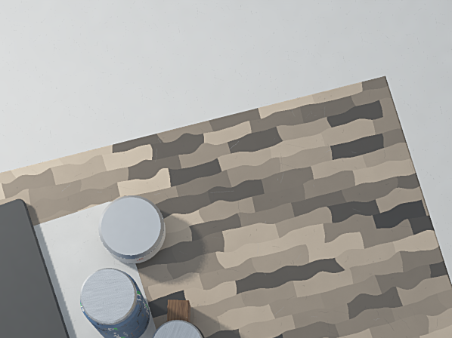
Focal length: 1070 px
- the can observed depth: 1.37 m
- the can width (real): 0.09 m
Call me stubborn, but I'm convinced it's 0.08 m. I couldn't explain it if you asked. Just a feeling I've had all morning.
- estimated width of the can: 0.09 m
